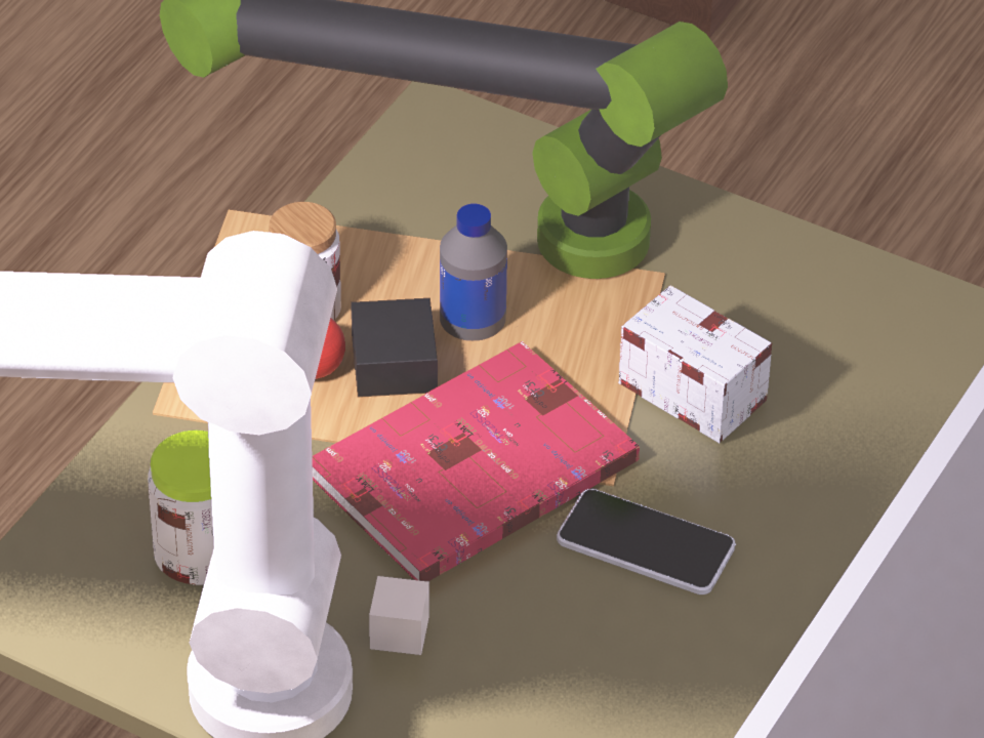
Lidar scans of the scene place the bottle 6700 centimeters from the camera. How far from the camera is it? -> It looks closer to 314 centimeters, so I'd double-check that 6700 centimeters.
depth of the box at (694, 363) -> roughly 307 centimeters
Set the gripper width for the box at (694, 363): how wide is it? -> roughly 10 centimeters
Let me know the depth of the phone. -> roughly 302 centimeters
